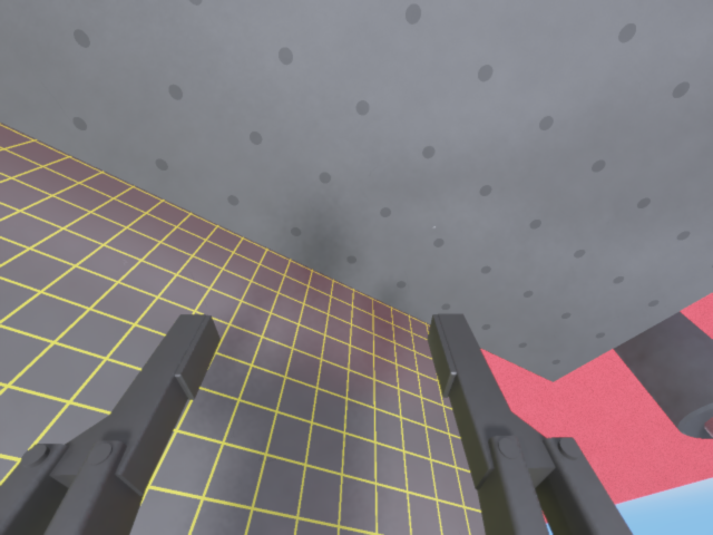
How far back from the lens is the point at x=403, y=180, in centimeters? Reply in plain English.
19.3 cm.
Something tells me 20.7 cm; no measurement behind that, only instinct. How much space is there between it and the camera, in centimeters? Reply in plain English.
It's 19.3 cm away.
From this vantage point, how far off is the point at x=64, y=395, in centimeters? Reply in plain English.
17 cm from the camera.
